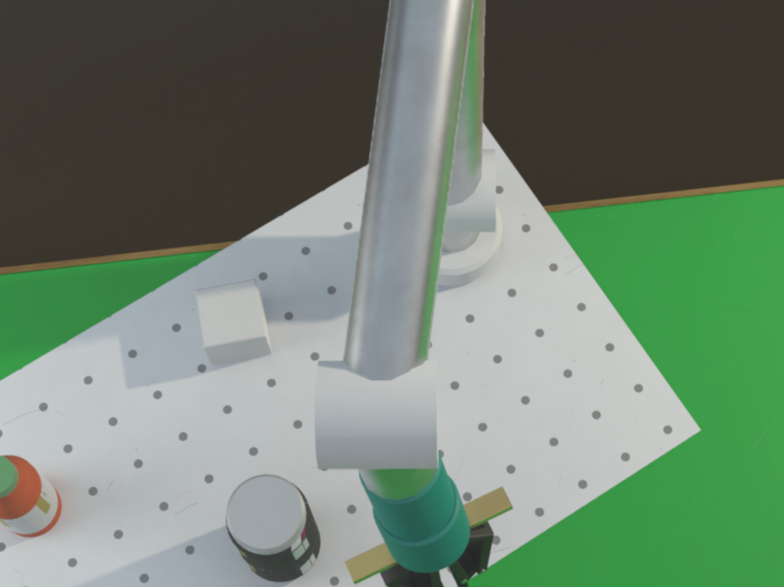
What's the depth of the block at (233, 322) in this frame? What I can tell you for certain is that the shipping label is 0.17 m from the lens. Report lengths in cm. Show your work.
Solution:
True size ≈ 5.3 cm
Endpoints: (201, 328), (265, 316)
Size in the image = √((265 − 201)² + (328 − 316)²) = 65 px
Focal length ≈ 1770 px
Distance from the camera = focal length × true size ÷ size in the image = 1770 × 5.3 ÷ 65 = 144.3 cm
